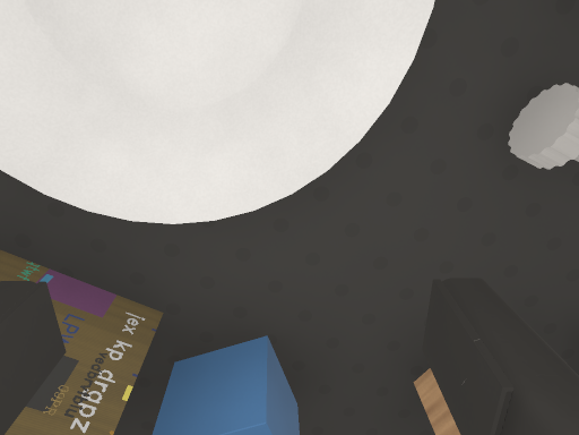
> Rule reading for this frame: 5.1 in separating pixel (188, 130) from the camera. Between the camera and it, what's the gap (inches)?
The camera sees pixel (188, 130) at a depth of 5.1 in.
